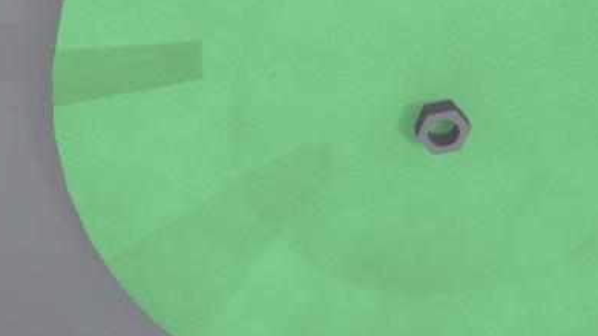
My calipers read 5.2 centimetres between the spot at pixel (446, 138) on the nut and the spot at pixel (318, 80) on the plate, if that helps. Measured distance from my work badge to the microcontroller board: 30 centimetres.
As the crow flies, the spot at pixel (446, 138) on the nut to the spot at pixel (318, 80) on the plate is 5.2 centimetres.
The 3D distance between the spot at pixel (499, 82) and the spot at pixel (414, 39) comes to 3.5 centimetres.
